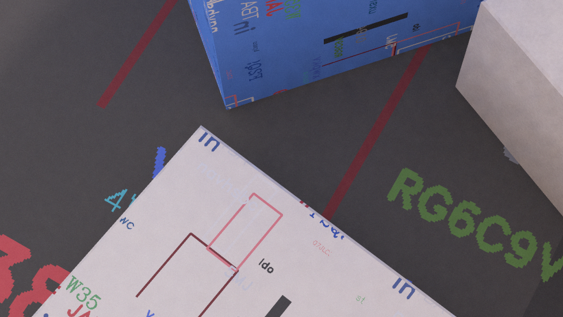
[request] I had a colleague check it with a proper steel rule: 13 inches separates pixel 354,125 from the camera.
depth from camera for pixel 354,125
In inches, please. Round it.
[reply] 13 inches
